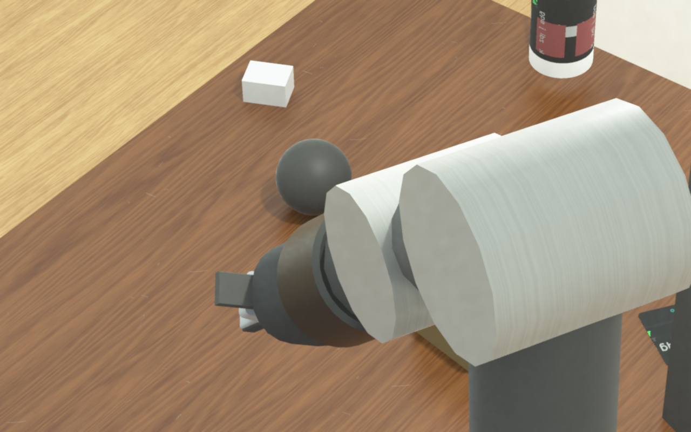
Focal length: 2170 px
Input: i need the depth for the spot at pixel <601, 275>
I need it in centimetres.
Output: 82.1 centimetres.
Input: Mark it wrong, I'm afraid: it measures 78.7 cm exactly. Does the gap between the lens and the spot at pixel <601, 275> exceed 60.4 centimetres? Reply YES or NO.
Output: YES.
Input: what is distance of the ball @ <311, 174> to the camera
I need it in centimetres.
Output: 151.9 centimetres.
